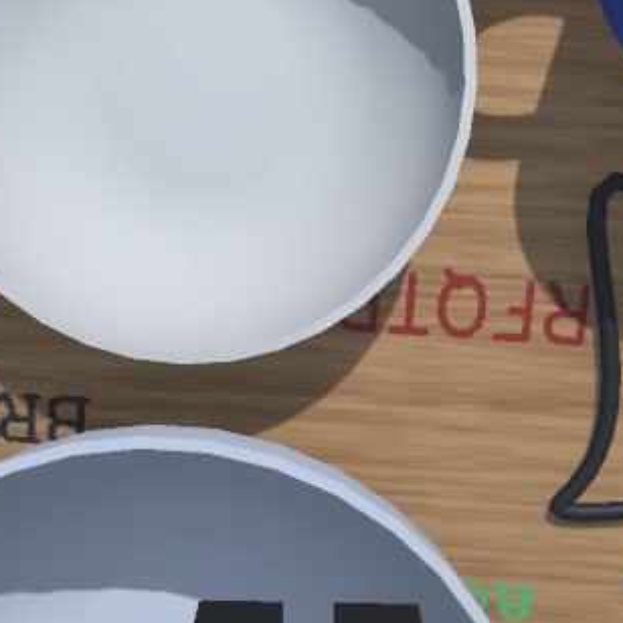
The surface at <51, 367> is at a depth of 295 millimeters.
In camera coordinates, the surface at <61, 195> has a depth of 277 millimeters.
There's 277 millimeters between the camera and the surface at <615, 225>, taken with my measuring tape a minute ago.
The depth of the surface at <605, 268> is 274 millimeters.
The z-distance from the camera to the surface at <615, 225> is 277 millimeters.
